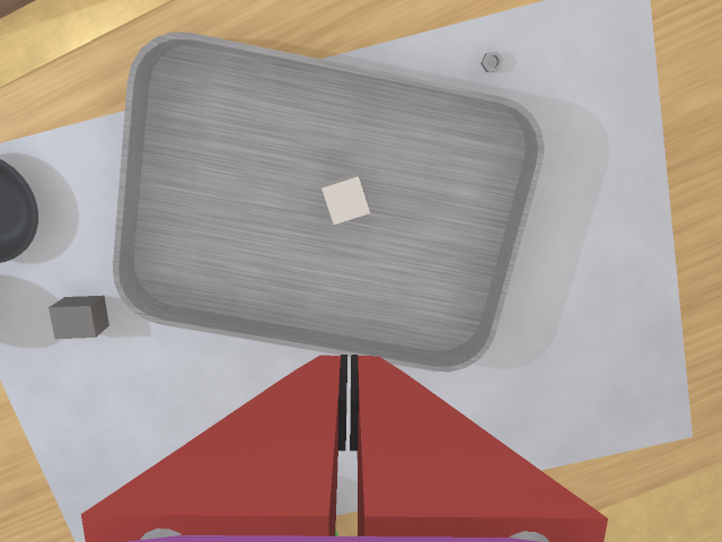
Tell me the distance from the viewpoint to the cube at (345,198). about 404 millimetres
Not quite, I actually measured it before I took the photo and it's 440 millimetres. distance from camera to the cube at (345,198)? 440 millimetres
